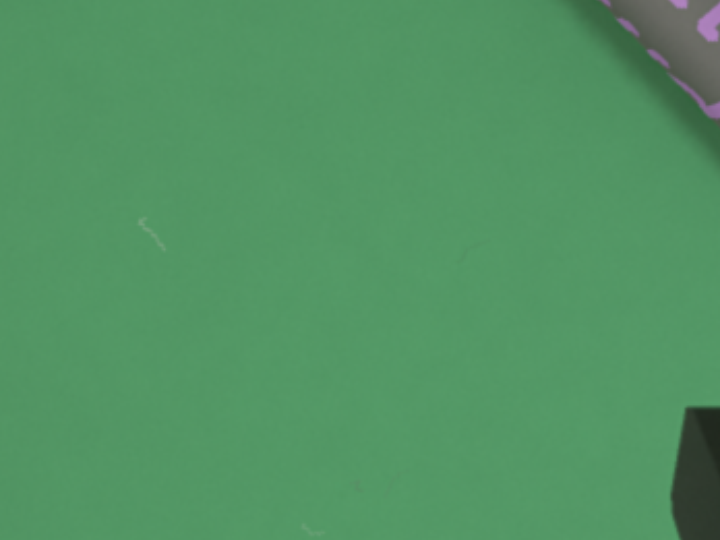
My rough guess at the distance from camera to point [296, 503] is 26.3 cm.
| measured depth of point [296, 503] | 18.4 cm |
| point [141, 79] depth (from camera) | 16.5 cm |
